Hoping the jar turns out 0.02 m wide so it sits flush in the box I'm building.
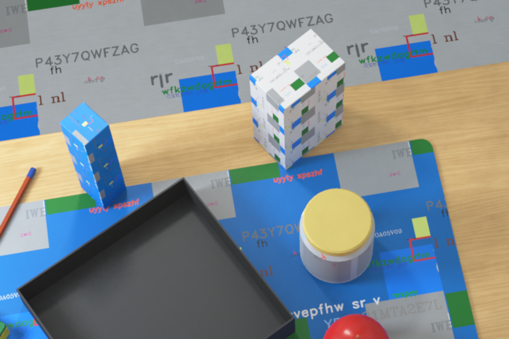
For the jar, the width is 0.09 m.
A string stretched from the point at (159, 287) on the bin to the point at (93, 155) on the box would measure 0.19 m.
